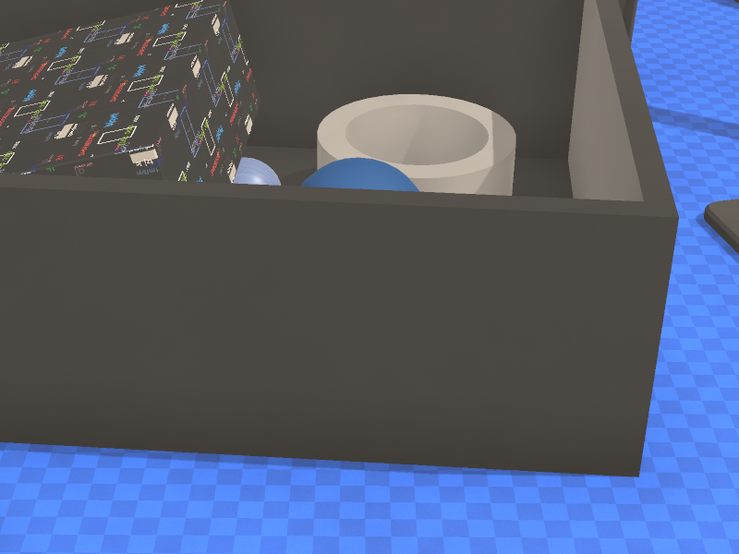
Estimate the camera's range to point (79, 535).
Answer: 504 millimeters
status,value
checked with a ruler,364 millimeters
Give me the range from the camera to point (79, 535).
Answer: 364 millimeters
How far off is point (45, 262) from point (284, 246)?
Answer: 67 millimeters
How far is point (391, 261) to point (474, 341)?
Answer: 34 millimeters
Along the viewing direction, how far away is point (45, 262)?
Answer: 365 millimeters
